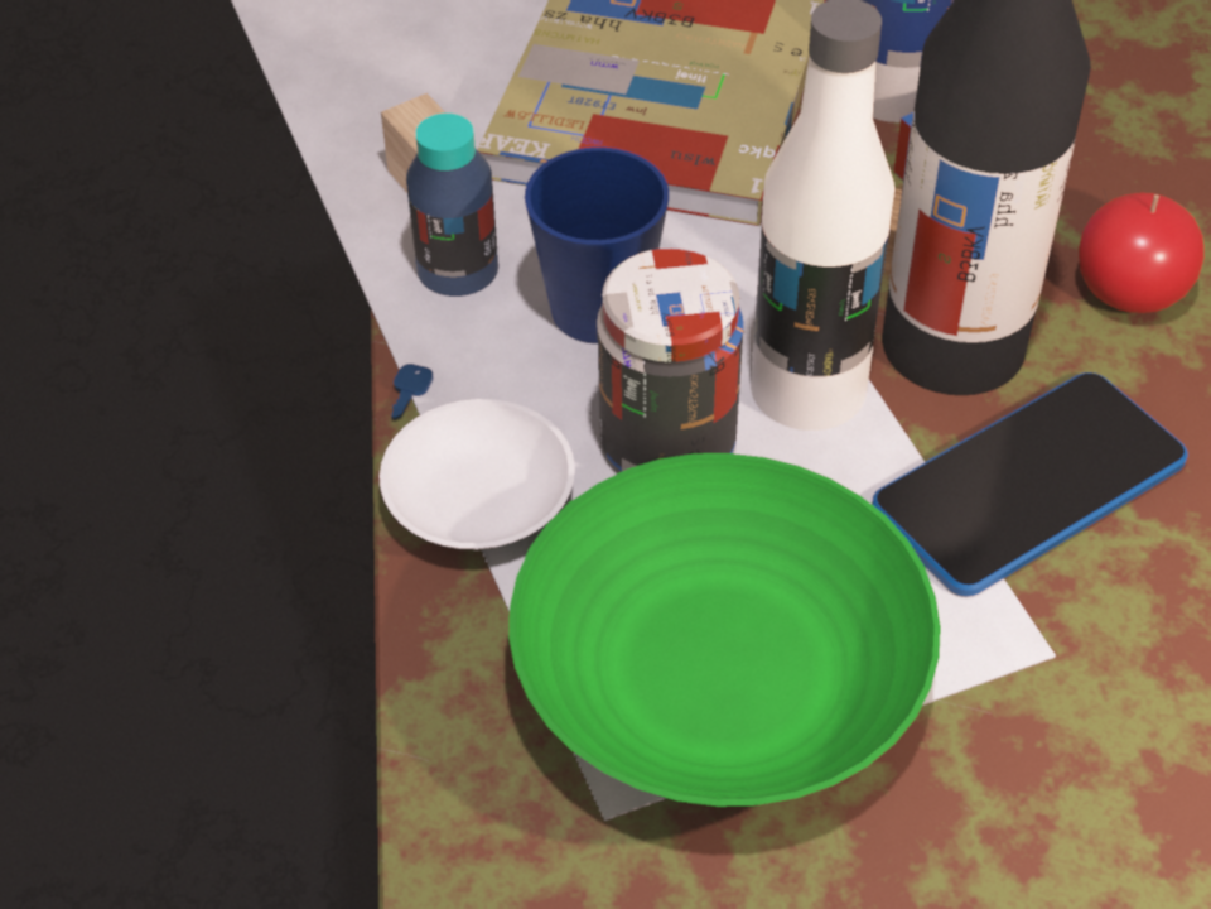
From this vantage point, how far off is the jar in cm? 86.4 cm.
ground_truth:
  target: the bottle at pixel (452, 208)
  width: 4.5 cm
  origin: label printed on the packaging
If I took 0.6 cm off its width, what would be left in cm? 3.9 cm.
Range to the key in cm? 98.2 cm.
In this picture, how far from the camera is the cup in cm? 100.6 cm.
